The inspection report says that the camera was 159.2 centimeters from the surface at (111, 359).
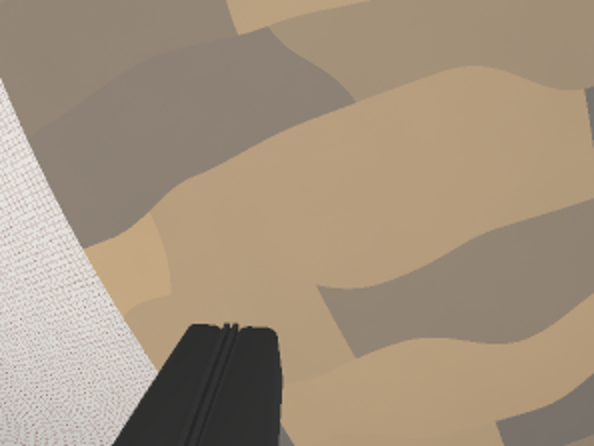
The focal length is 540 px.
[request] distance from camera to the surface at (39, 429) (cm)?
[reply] 182.7 centimeters.
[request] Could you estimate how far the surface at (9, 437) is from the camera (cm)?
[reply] 189.6 centimeters.
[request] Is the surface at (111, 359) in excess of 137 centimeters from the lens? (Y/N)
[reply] Y.
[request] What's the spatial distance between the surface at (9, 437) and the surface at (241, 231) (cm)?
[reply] 221.7 centimeters.
